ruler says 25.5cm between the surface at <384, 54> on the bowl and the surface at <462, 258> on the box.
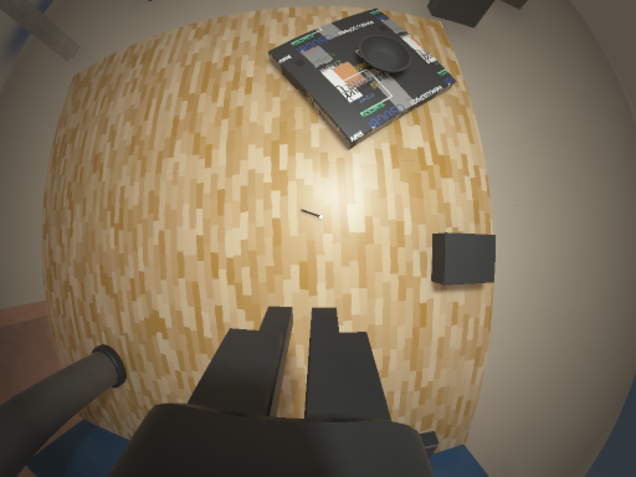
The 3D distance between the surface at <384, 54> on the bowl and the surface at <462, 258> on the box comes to 25.5cm.
